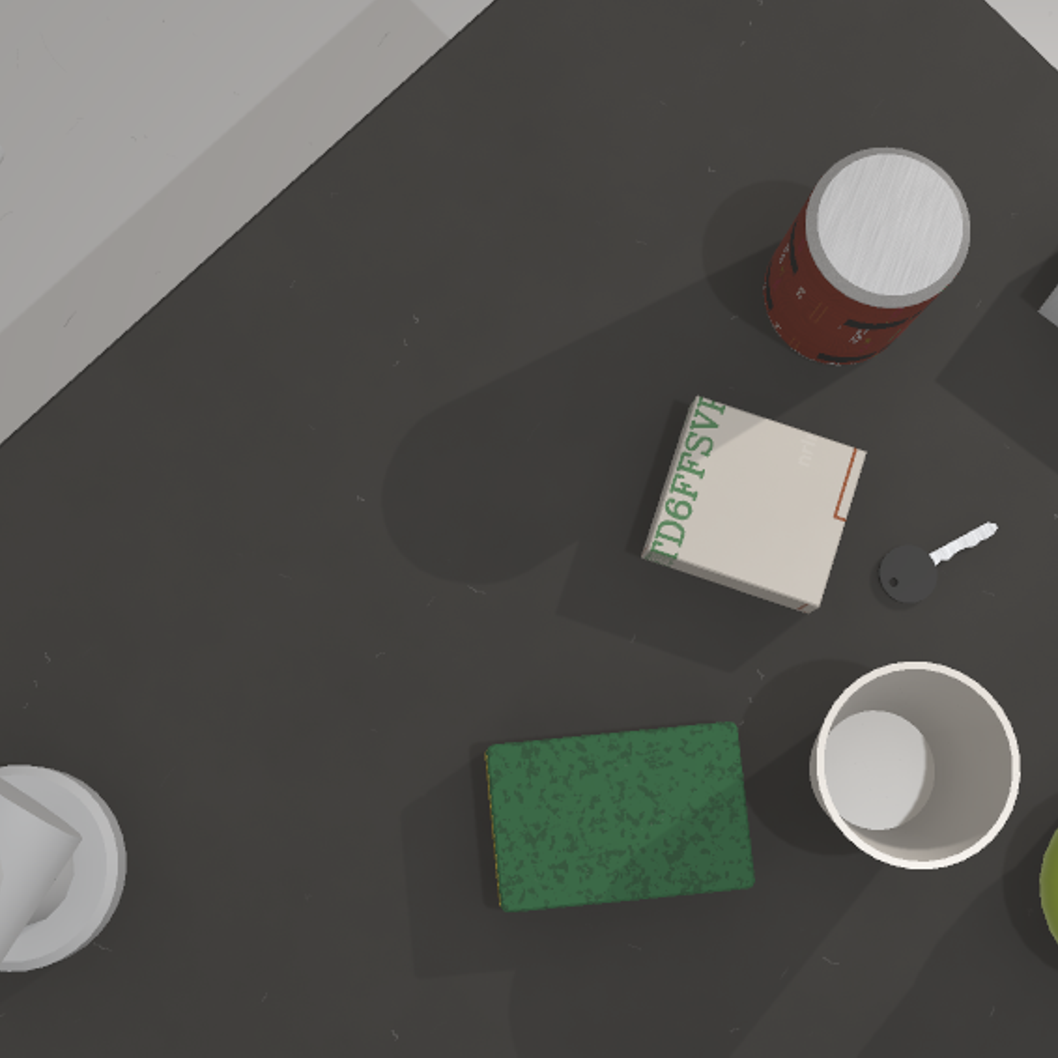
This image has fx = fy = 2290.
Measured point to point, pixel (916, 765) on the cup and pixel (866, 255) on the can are 9.1 inches apart.
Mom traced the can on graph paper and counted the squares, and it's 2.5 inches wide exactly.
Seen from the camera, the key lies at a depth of 39.8 inches.
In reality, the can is 2.5 inches wide.
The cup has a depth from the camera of 39.2 inches.
